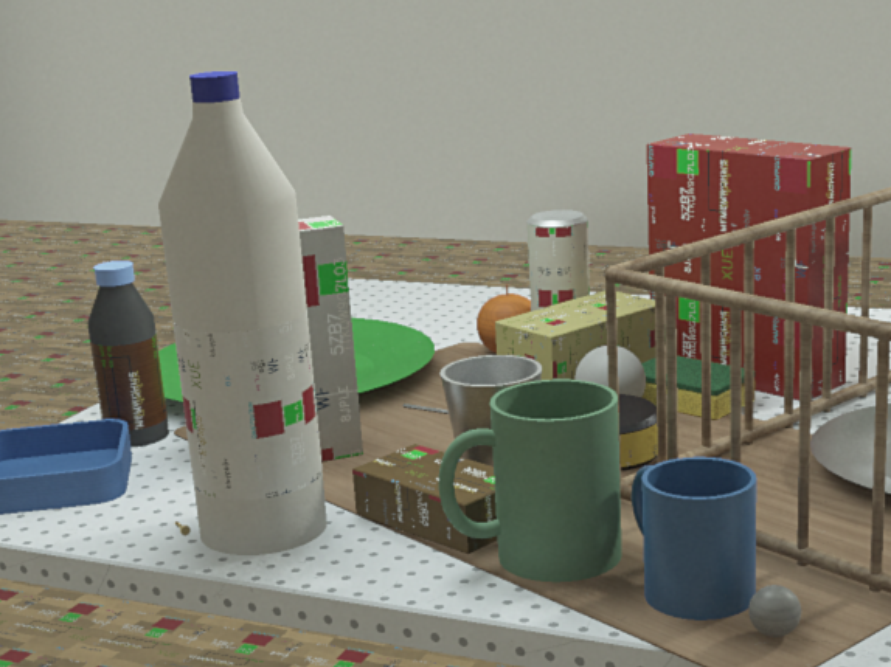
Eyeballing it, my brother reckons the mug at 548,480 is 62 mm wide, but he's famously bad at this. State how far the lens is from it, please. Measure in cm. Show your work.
Actual size ≈ 11.1 cm
Edges: (438, 484), (618, 479)
Size in pixels = √((618 - 438)² + (484 - 479)²) = 180 px
Focal length ≈ 1520 px
Depth = focal length × actual size / size in pixels = 1520 × 11.1 / 180 = 93.7 cm
